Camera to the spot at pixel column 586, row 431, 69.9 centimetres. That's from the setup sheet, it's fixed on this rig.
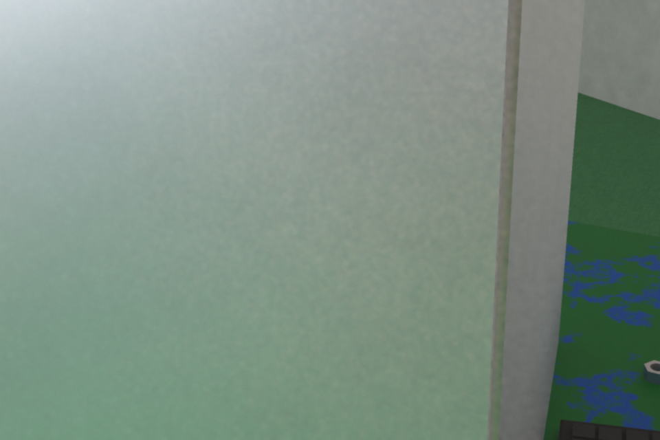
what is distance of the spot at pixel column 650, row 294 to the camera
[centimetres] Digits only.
89.5
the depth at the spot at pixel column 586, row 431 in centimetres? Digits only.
69.9
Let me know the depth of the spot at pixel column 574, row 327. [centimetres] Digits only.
84.9
